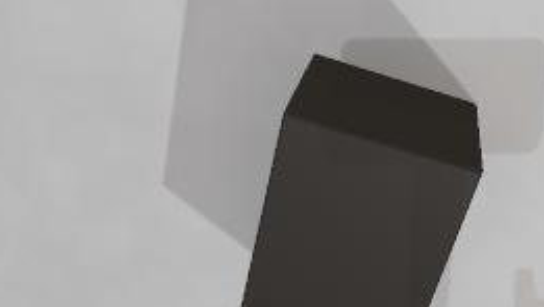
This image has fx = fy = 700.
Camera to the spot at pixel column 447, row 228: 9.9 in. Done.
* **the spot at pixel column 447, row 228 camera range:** 9.9 in
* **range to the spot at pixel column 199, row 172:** 13.5 in
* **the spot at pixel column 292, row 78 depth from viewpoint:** 12.3 in
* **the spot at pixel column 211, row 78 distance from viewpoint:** 12.7 in
